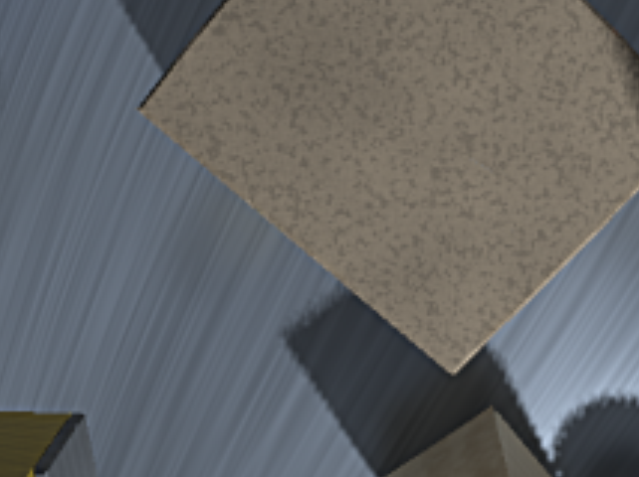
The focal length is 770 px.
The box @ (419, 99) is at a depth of 11.5 centimeters.
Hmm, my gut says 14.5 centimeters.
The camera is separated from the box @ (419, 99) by 11.5 centimeters.
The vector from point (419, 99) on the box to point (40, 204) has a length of 8.1 centimeters.
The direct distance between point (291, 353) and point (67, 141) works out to 6.2 centimeters.
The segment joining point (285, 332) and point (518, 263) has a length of 5.3 centimeters.
